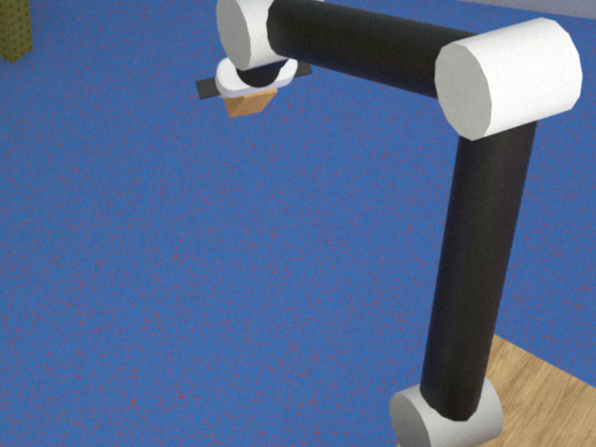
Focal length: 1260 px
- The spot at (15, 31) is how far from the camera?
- Its depth is about 310.9 cm.
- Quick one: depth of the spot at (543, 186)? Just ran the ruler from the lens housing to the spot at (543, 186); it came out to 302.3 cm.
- It's 302.3 cm, as stated.
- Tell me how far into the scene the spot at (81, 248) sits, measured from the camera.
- The depth is 275.8 cm.
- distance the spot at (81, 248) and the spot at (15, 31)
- It comes to 67.6 cm.
